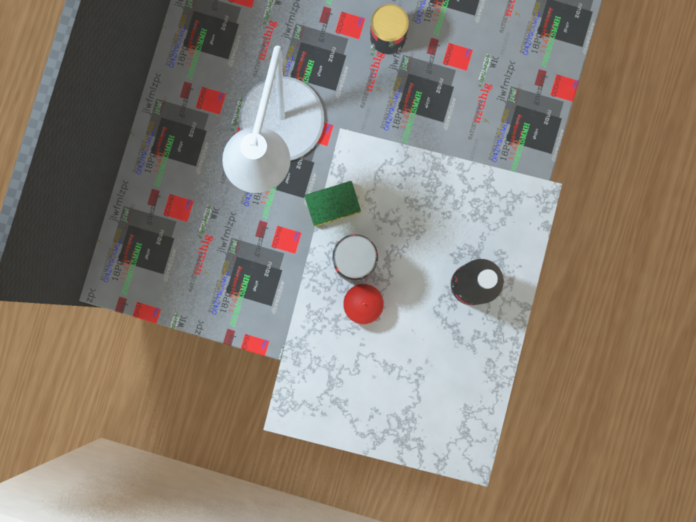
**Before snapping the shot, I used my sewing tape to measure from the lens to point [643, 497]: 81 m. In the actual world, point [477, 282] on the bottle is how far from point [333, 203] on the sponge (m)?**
0.37 m

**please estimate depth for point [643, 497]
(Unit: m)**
About 3.25 m, going by the photo. Is 81 m a typo?

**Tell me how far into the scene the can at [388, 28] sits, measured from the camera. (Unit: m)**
2.33 m

